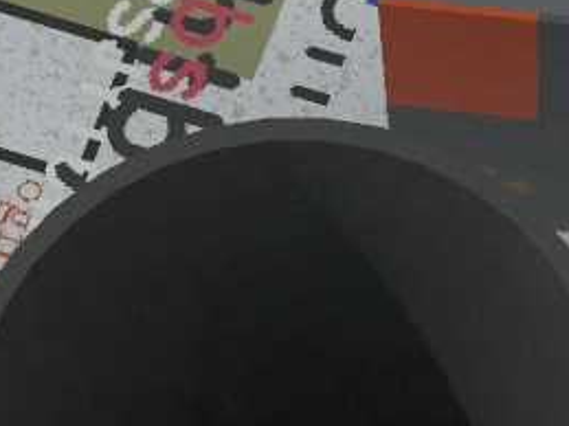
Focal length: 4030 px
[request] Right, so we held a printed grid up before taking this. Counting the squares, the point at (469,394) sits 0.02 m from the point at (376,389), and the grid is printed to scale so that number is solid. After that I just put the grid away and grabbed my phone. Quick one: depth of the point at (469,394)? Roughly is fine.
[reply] The camera is 0.58 m from the point at (469,394).
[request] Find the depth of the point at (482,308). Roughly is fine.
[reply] 0.56 m.
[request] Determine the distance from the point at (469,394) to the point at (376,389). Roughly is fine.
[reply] I get 0.02 m.
